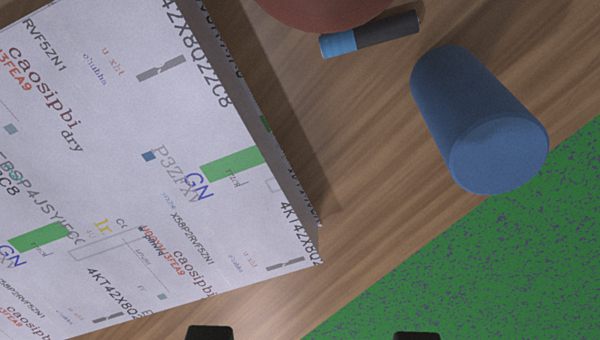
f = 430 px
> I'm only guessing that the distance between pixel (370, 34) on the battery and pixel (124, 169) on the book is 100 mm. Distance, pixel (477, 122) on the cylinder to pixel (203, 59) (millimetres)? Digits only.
107
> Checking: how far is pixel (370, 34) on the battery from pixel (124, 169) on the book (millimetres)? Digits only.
130
